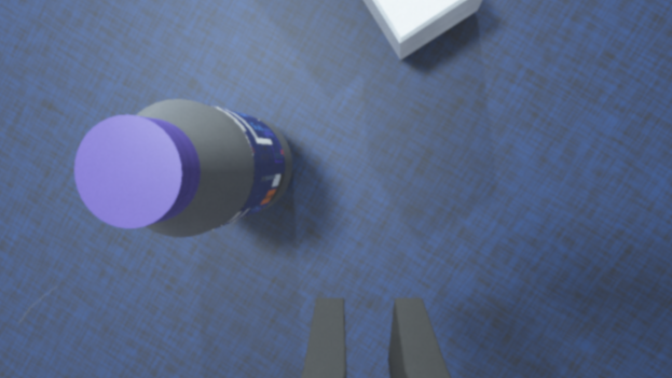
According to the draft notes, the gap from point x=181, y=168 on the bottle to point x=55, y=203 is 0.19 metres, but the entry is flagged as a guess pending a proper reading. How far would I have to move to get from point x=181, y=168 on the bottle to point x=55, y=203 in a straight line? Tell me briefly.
The distance from point x=181, y=168 on the bottle to point x=55, y=203 is 0.152 metres.
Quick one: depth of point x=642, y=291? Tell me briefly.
The z-distance from the camera to point x=642, y=291 is 0.226 metres.
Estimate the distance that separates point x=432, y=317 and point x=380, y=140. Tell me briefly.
The straight-line distance between point x=432, y=317 and point x=380, y=140 is 0.082 metres.
